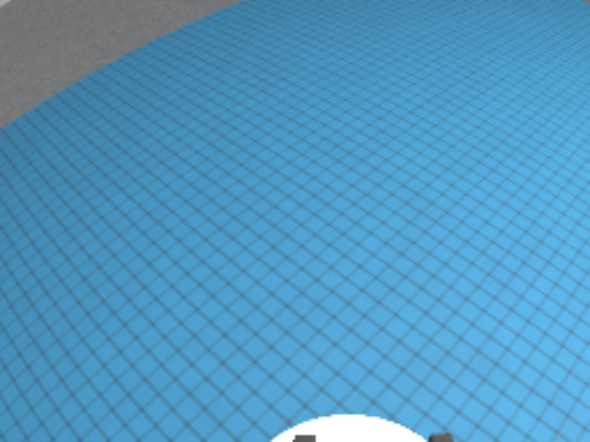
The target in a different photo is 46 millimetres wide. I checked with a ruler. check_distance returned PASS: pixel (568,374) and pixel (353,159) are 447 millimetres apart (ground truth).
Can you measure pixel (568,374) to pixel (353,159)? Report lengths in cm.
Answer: 44.7 centimeters
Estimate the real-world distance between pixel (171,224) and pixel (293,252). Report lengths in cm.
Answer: about 18.5 centimeters
